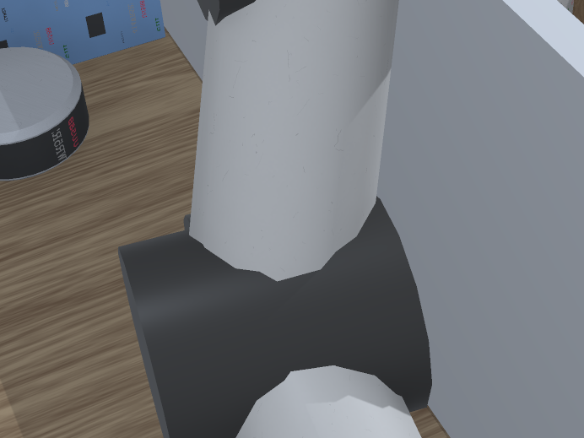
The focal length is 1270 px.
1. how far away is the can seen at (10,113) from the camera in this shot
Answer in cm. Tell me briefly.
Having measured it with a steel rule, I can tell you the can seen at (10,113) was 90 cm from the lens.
90 centimeters.
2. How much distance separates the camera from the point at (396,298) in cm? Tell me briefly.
38.5 centimeters.
